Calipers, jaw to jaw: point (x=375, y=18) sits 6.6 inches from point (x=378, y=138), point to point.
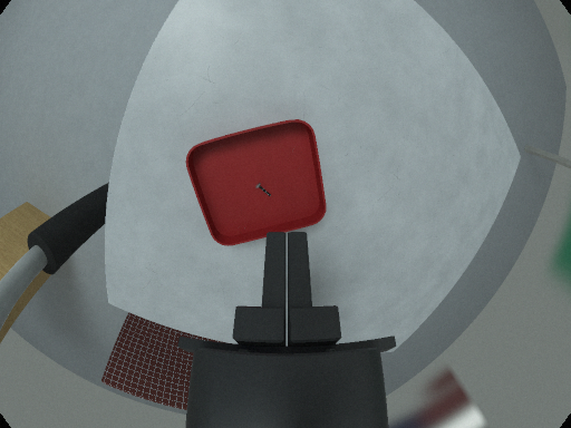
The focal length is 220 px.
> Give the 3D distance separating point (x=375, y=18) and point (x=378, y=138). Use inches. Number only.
6.6
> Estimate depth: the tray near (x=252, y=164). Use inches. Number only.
9.2
